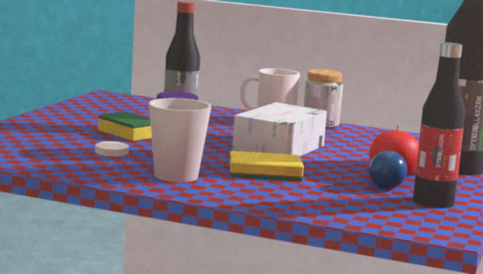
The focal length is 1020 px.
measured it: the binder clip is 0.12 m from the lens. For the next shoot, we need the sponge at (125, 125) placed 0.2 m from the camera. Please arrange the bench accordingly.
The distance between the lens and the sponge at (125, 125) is 1.73 m.
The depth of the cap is 1.62 m.
